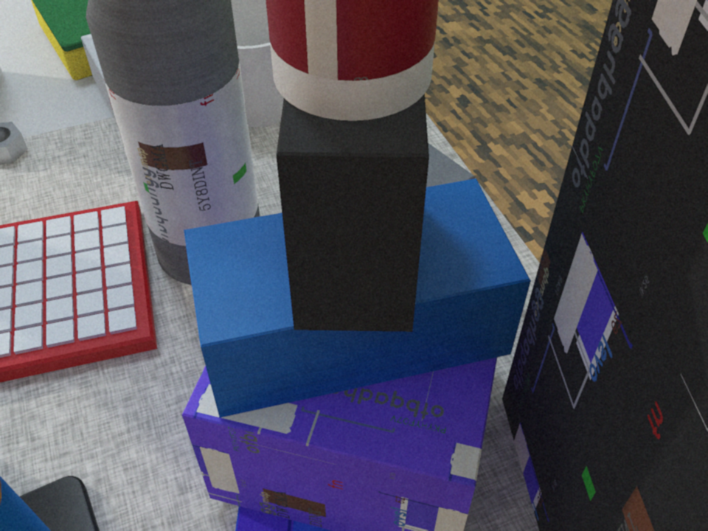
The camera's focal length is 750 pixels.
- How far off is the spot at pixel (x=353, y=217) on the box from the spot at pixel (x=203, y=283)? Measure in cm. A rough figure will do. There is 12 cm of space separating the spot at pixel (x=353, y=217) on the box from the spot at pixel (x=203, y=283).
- 12 cm
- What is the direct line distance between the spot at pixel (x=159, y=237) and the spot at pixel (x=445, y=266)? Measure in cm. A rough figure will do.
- 31 cm
